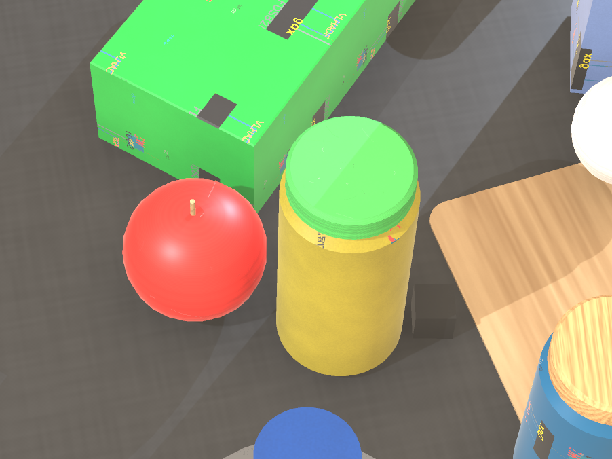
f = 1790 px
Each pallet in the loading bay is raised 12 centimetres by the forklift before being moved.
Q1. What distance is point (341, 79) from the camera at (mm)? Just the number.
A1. 931

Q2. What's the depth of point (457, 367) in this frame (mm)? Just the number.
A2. 865

